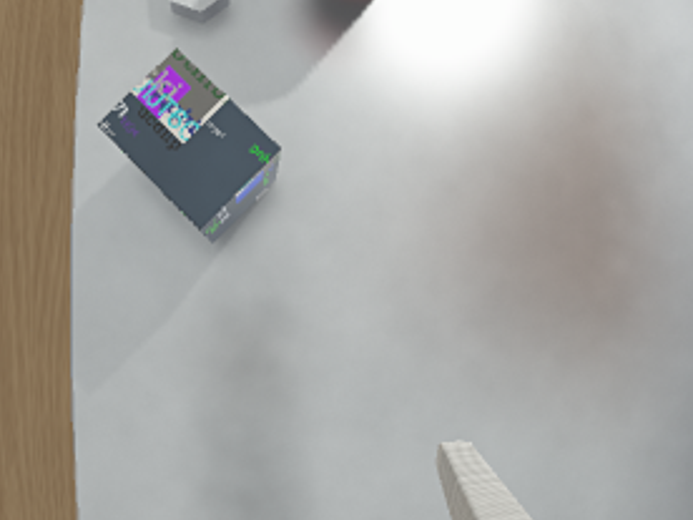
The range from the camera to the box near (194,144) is 0.307 meters.
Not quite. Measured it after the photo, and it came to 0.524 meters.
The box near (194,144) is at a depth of 0.524 meters.
